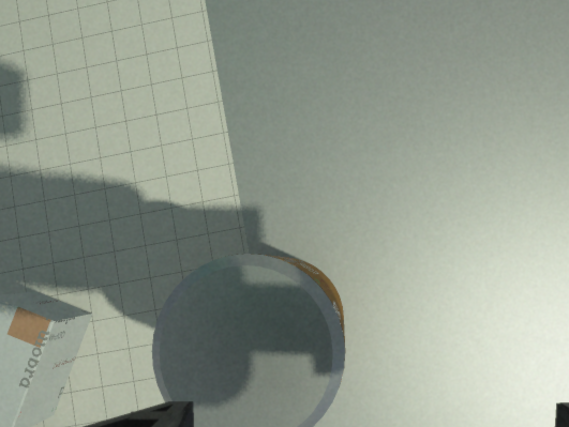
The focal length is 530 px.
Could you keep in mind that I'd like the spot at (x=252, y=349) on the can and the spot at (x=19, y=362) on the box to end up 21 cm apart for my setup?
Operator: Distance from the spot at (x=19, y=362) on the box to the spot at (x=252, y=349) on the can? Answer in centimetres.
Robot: 15.4
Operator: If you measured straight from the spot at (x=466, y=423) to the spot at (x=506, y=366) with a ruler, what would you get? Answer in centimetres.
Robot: 3.7
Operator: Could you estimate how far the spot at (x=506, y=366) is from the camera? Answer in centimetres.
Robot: 28
